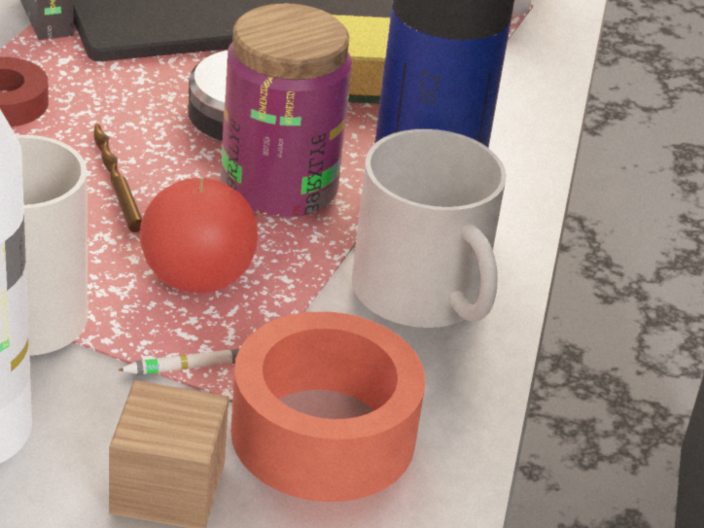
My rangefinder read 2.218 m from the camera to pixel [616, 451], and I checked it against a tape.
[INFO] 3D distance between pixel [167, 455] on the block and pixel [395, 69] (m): 0.385
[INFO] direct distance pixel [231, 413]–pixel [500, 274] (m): 0.282
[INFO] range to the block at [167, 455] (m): 1.007
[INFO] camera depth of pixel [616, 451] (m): 2.218
